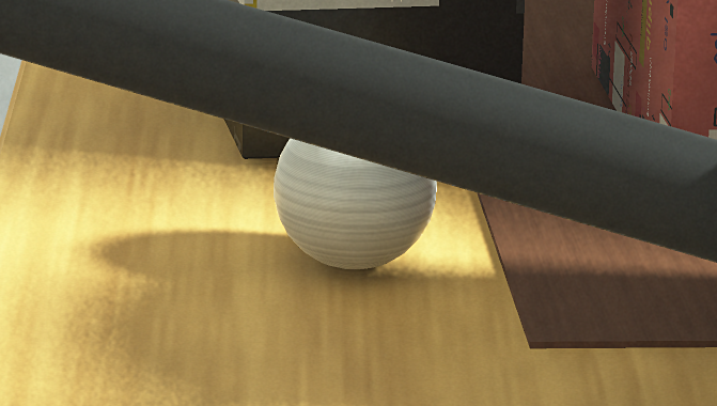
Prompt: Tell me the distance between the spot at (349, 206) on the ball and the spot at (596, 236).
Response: 77 millimeters

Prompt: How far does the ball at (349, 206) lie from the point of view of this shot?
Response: 797 millimeters

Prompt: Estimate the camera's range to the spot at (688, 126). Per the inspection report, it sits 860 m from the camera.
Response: Roughly 863 millimeters. The 860 m figure must have the wrong number or unit.

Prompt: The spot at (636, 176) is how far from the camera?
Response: 609 millimeters

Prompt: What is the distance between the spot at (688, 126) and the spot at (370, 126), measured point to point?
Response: 259 millimeters

